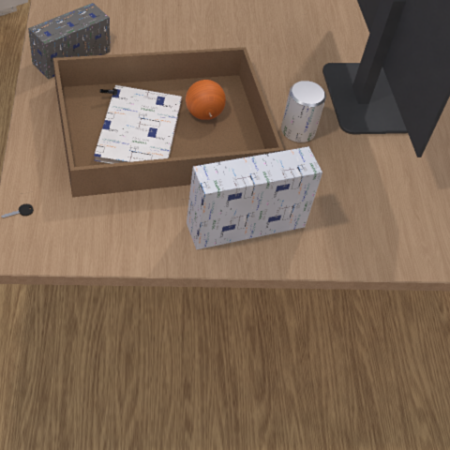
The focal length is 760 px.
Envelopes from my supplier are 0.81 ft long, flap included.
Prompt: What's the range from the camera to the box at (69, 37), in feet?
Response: 5 ft

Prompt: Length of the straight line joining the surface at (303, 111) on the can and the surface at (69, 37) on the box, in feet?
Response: 1.6 ft

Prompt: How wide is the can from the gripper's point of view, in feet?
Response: 0.2 ft

